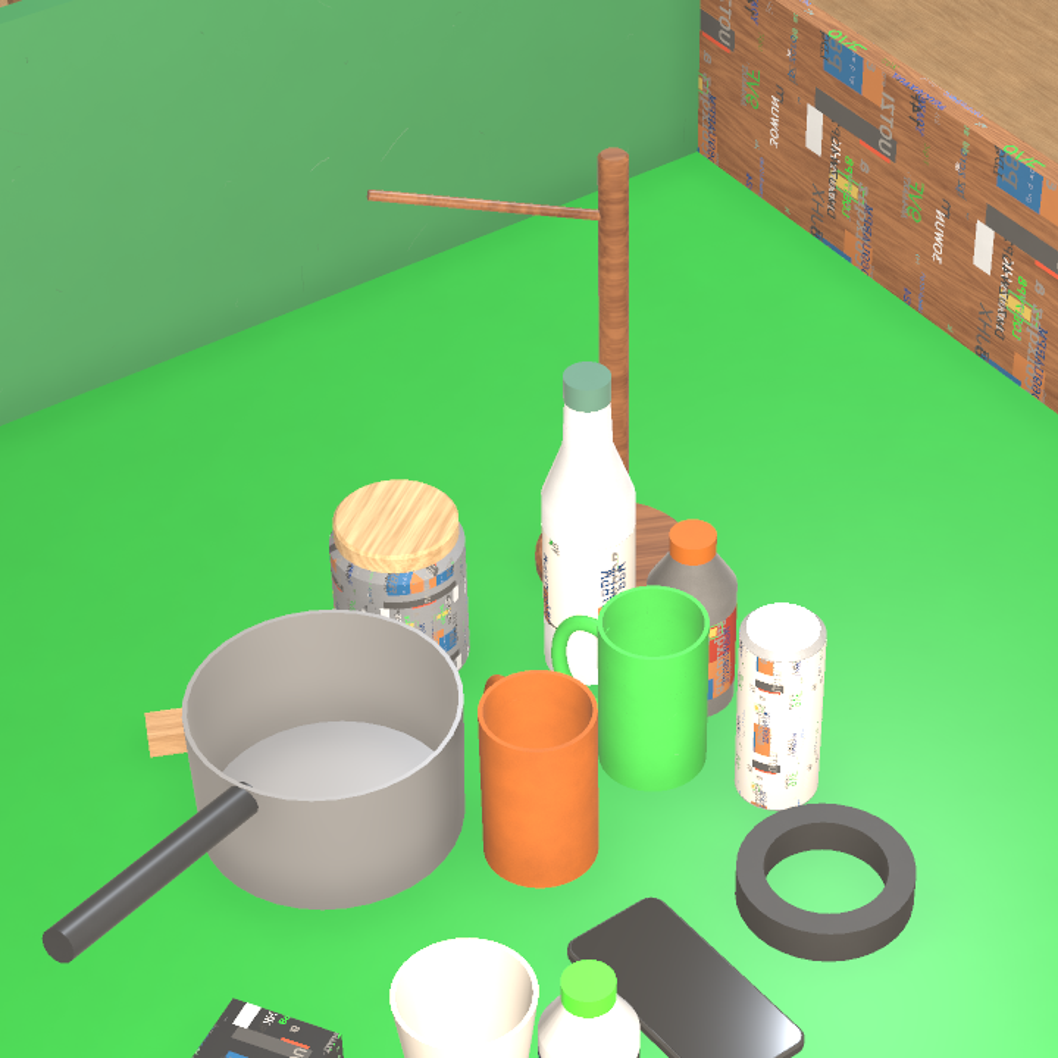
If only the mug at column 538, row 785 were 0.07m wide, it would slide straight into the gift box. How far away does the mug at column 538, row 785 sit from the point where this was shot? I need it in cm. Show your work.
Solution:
Actual span ≈ 6.9 cm
Opposite edges: (481, 779), (597, 778)
Span in the image = sqrt((597 - 481)^2 + (779 - 778)^2) = 116 px
Focal length ≈ 2950 px
Depth = focal length * actual span / span in the image = 2950 * 6.9 / 116 = 175.5 cm
